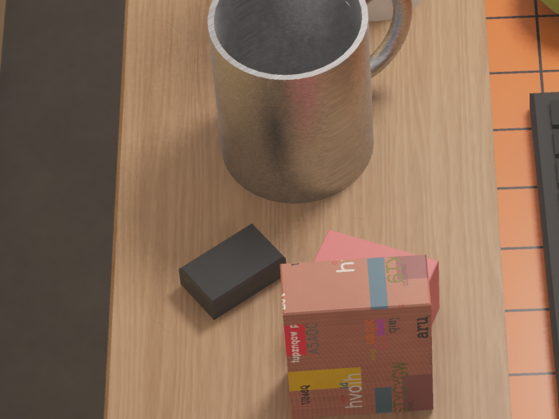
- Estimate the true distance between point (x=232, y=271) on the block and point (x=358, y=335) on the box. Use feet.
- 0.4 feet.
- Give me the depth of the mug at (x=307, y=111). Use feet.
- 4.9 feet.
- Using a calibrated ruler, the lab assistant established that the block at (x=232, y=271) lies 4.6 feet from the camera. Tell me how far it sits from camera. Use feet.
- 4.6 feet.
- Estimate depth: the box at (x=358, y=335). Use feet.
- 4.3 feet.
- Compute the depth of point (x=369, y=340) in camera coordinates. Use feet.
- 4.3 feet.
